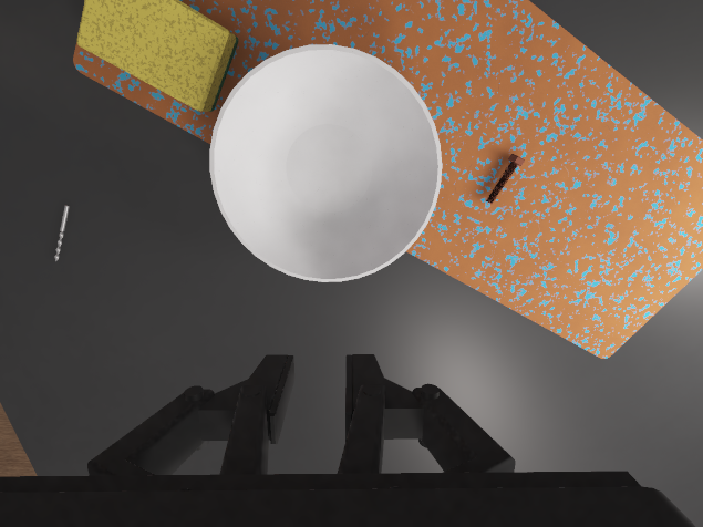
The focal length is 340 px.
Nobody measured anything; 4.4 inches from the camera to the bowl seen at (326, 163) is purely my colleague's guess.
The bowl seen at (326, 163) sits 11.8 inches from the camera.
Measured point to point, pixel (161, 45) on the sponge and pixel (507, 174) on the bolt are 11.3 inches apart.
